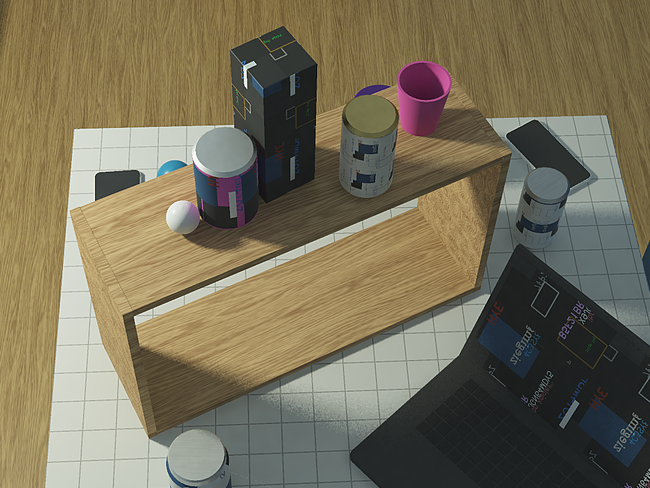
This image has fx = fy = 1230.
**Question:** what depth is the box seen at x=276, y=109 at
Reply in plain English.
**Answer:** The box seen at x=276, y=109 sits about 136 centimeters away.

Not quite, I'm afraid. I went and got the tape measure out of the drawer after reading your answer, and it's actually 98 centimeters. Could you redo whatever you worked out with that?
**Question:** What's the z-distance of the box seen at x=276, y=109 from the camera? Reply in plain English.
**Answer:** It's 98 centimeters away.

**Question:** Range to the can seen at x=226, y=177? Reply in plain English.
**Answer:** That's 99 centimeters.

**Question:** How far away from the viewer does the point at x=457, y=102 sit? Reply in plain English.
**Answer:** The depth is 114 centimeters.

